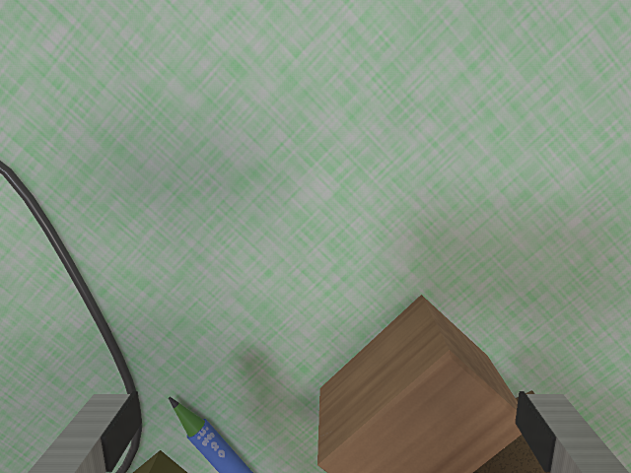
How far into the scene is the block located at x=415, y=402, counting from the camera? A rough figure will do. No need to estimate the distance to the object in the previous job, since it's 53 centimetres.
The range from the camera to the block located at x=415, y=402 is 15 centimetres.
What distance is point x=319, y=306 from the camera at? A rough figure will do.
Point x=319, y=306 sits 20 centimetres from the camera.
